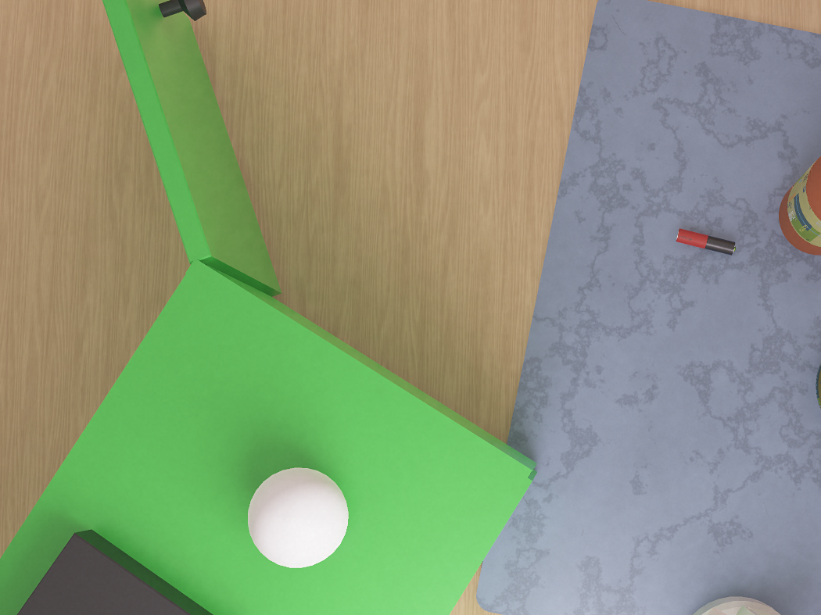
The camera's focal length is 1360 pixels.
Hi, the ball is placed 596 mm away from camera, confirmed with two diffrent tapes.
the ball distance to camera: 596 mm.
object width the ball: 44 mm.
